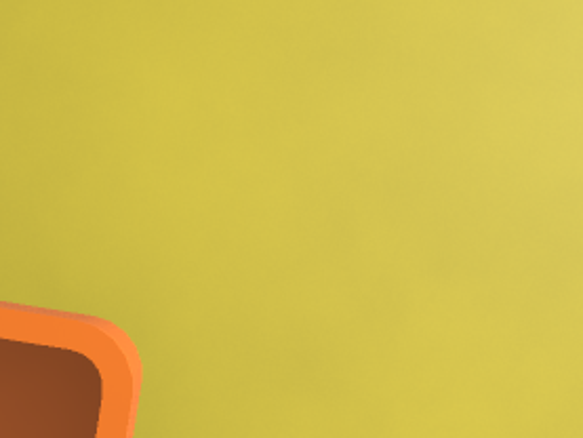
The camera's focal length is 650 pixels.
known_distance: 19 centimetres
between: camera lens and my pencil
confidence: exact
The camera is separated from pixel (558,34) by 18.2 centimetres.
